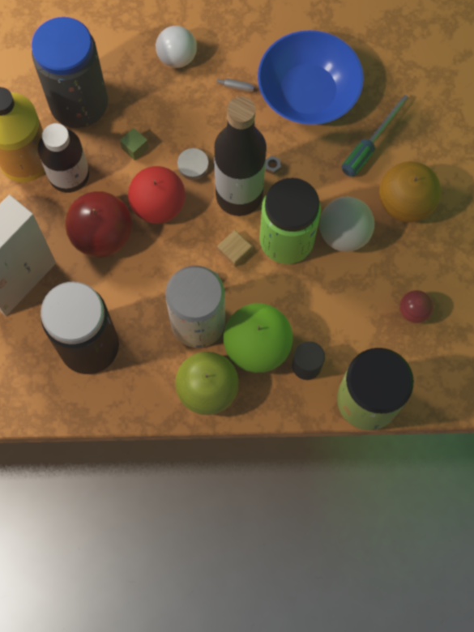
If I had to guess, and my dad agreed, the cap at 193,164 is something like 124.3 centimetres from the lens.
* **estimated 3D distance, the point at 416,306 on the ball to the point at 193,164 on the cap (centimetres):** 33.3
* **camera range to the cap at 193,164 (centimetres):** 133.2
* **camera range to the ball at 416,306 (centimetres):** 125.4
